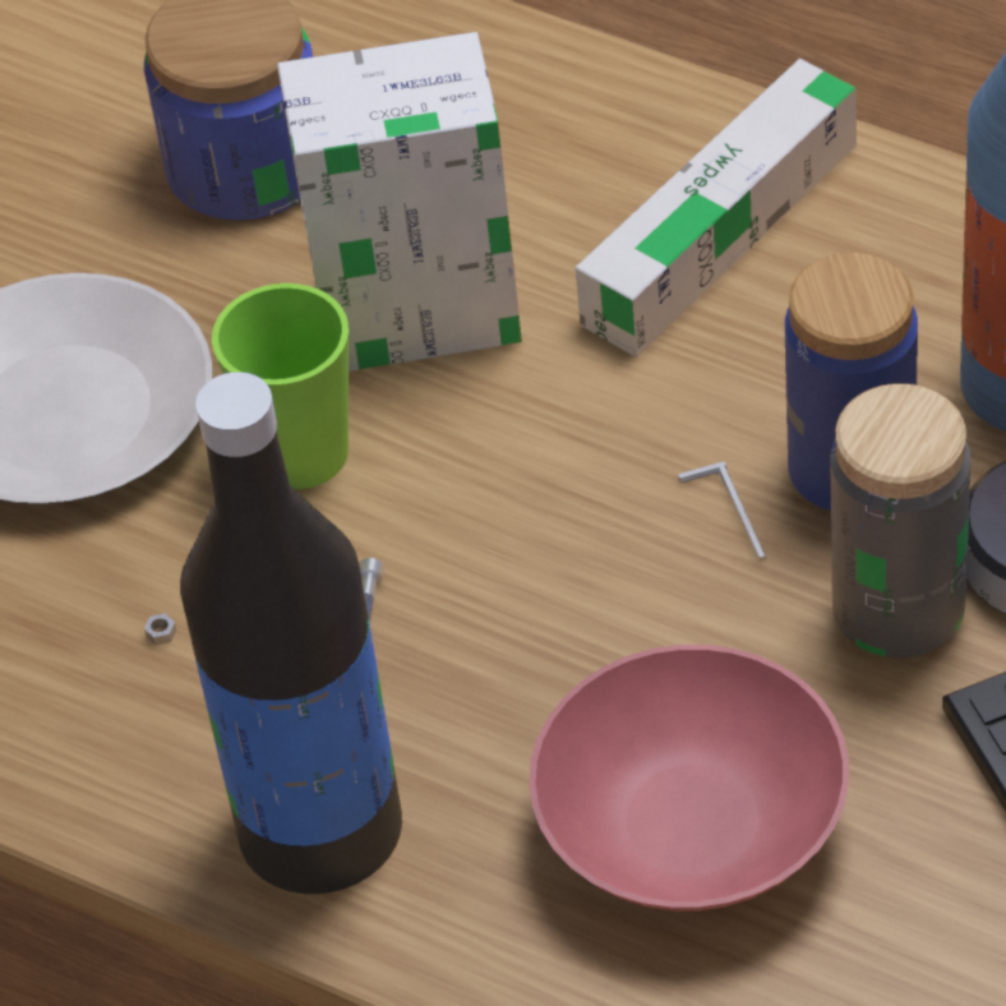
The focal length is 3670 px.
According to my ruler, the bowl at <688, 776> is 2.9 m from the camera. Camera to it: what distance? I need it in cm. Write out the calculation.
Depth ≈ 290.0 cm (from the question)
So the depth is 290.0 cm.
